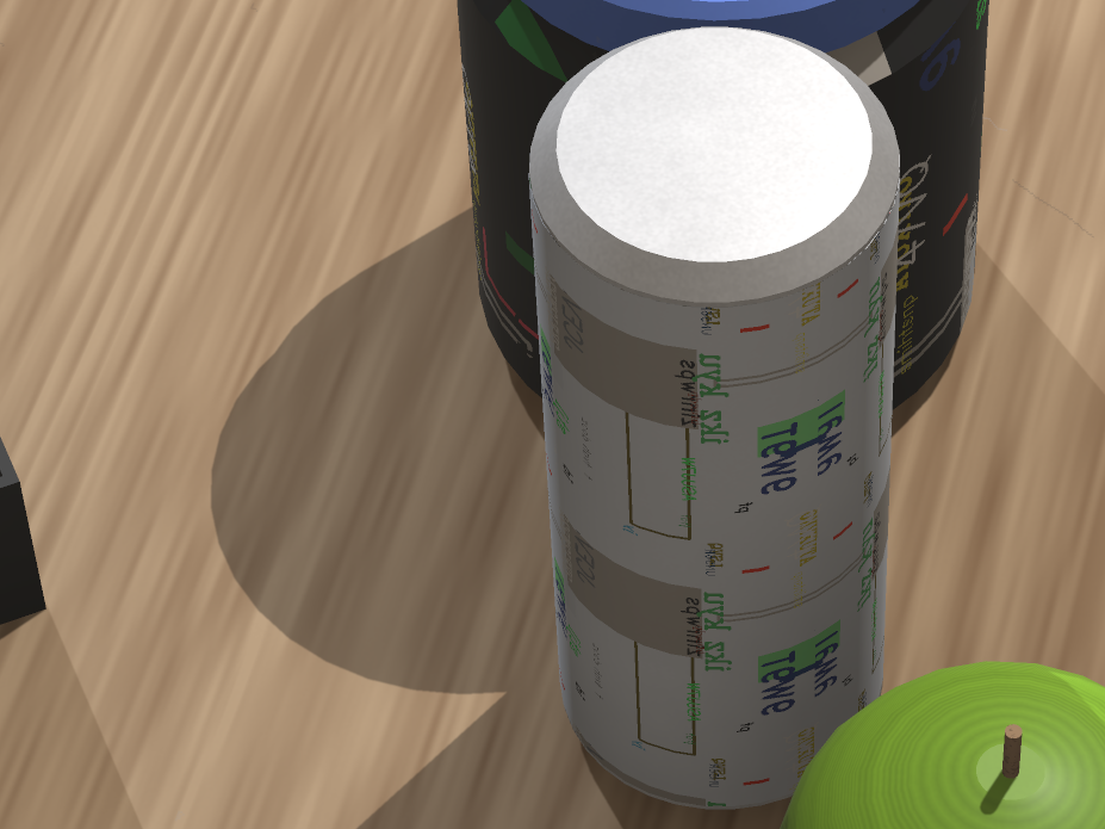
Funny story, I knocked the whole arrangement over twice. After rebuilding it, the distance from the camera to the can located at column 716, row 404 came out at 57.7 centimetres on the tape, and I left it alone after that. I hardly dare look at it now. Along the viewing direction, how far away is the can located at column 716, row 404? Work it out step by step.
Depth = 57.7 cm (your figure)
No estimate is needed, so the answer is 57.7 cm.
